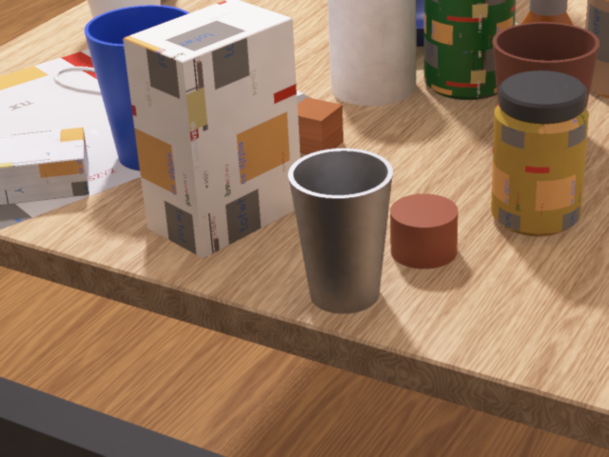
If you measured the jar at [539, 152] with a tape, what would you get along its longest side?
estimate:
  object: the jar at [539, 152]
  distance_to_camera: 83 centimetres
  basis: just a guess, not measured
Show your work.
Depth ≈ 89.3 cm
Endpoints: (537, 235), (543, 71)
Apparent size = √((543 - 537)² + (235 - 71)²) = 164 px
Focal length ≈ 1250 px
Physical size = depth · apparent size / focal length = 89.3 · 164 / 1250 = 11.7 cm
